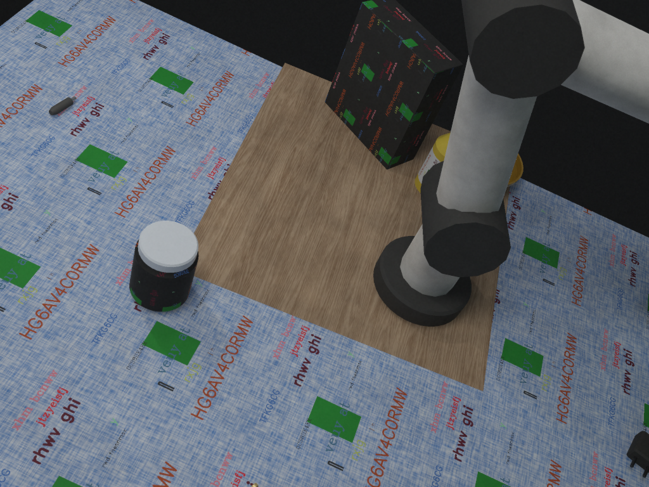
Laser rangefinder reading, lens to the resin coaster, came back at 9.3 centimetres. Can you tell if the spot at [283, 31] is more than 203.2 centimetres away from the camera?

yep

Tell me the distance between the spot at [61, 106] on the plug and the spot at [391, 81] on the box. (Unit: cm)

Somewhere around 48.3 centimetres.

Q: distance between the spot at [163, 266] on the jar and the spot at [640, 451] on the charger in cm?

About 65.1 centimetres, straight-line.

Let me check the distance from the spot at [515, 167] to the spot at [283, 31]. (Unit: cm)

The distance is about 135.4 centimetres.

